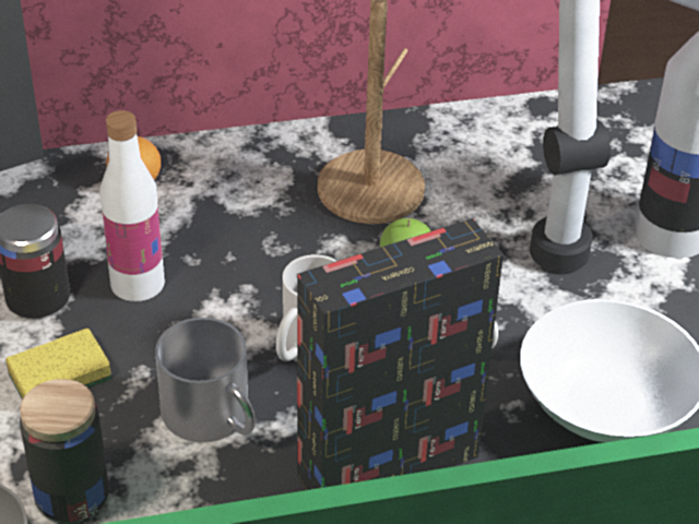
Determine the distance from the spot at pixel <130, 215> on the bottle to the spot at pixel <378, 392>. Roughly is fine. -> 0.4 meters
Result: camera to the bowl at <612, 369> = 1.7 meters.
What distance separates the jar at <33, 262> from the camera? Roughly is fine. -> 1.7 meters
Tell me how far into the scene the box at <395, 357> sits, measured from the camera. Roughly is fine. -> 1.4 meters
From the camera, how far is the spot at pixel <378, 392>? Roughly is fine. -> 1.5 meters
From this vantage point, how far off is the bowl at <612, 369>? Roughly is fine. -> 1.7 meters
